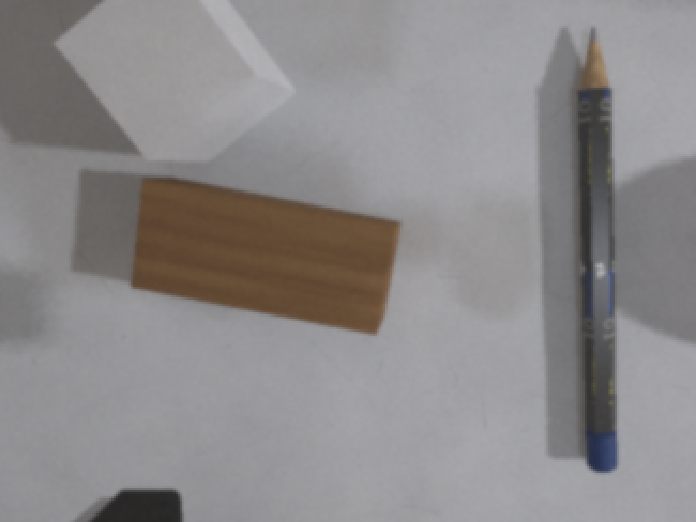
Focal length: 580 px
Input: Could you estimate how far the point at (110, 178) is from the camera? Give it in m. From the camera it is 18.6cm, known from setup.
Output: 0.186 meters
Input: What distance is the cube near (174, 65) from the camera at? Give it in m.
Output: 0.142 meters
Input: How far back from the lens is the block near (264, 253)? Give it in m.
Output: 0.164 meters
